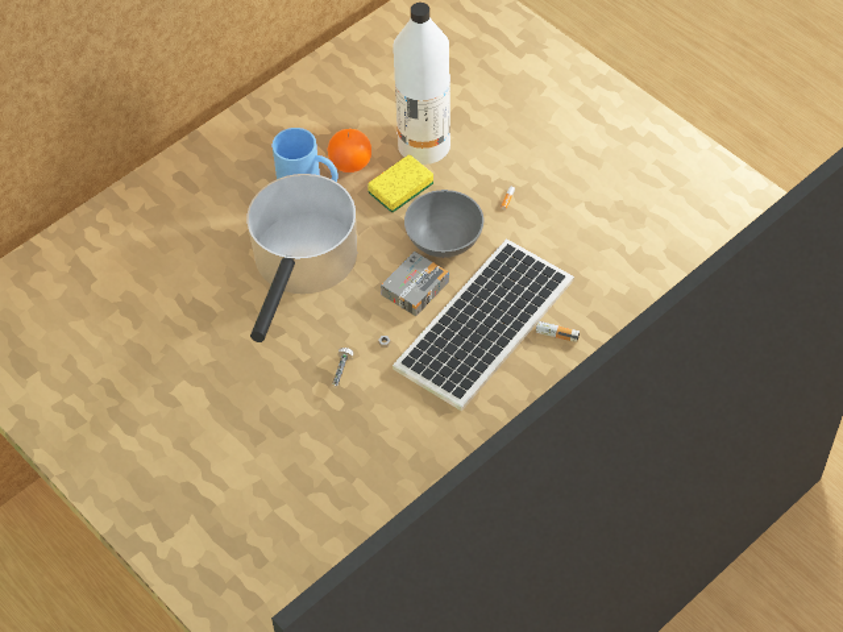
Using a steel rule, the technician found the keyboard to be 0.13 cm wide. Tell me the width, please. That 0.13 cm doesn't fit this picture. I'd estimate 0.13 m.
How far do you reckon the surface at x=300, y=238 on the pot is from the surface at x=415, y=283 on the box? Approx. 0.22 m.
